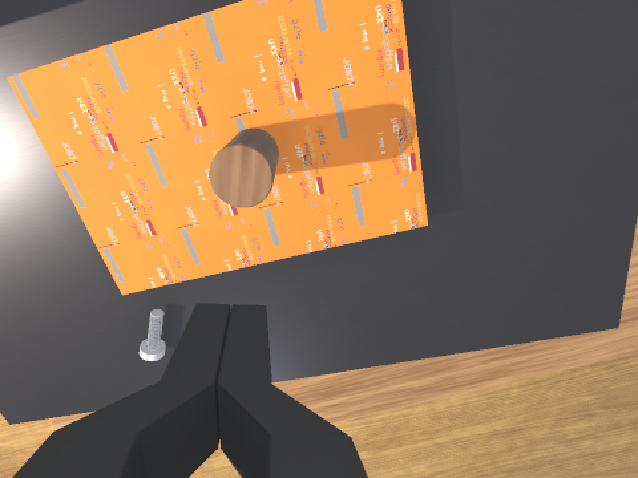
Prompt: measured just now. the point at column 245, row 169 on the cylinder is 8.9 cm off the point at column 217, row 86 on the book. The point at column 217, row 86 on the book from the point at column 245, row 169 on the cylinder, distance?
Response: 8.9 cm

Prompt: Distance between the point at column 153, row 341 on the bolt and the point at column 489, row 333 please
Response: 34.9 cm

